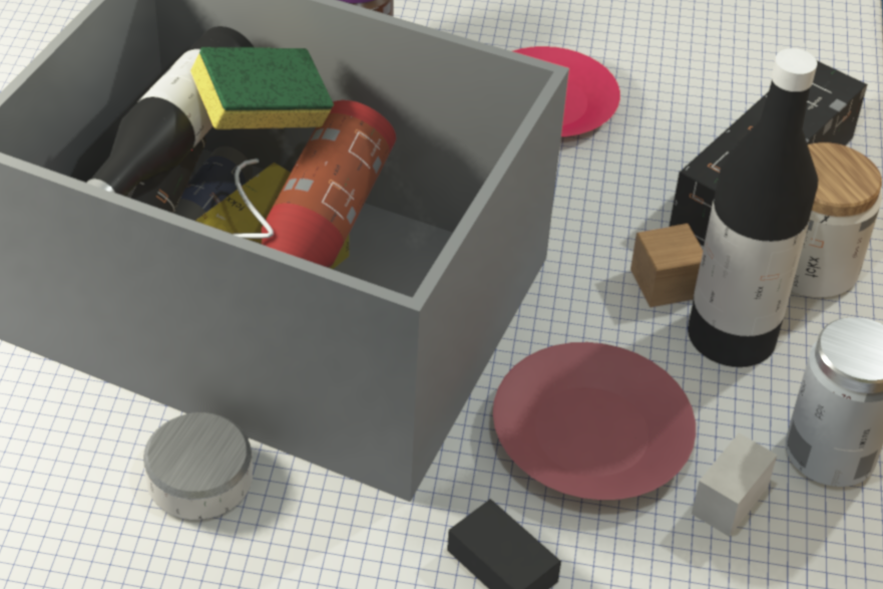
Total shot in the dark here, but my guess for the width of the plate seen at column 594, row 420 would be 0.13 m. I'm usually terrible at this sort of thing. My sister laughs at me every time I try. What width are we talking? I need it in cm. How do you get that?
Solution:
Depth ≈ 136.7 cm
Opposite edges: (494, 420), (695, 420)
Size in the image = 695 - 494 = 201 px
Focal length ≈ 1690 px
Real size = depth * size in the image / focal length = 136.7 * 201 / 1690 = 16.3 cm
